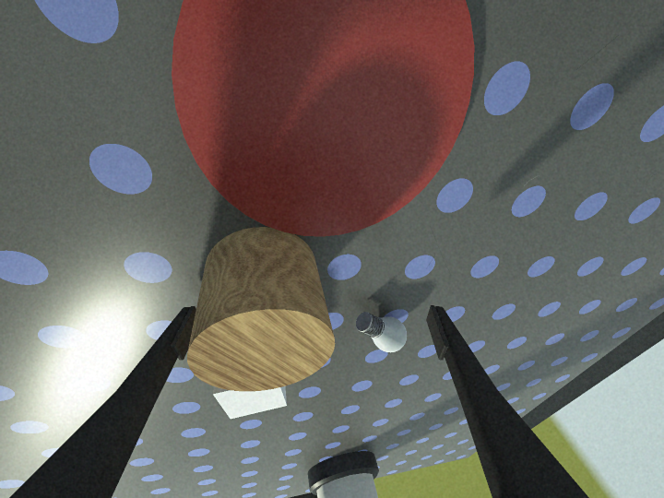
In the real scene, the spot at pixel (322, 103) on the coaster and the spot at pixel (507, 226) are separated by 4.7 in, point to point.
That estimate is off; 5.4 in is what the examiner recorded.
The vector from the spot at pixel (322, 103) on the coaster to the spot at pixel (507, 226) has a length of 5.4 in.
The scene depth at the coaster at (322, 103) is 4.1 in.
